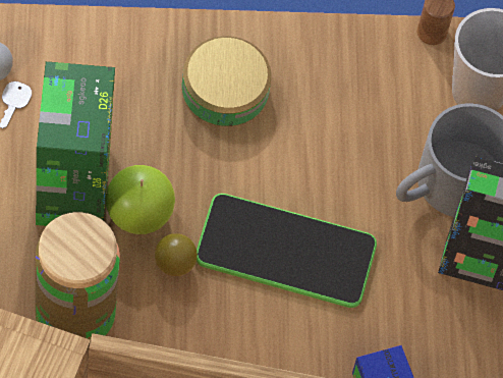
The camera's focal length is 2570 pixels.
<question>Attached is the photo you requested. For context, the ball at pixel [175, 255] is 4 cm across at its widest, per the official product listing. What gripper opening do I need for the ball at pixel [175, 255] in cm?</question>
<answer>4 cm</answer>
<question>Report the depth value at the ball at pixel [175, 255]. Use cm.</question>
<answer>~246 cm</answer>
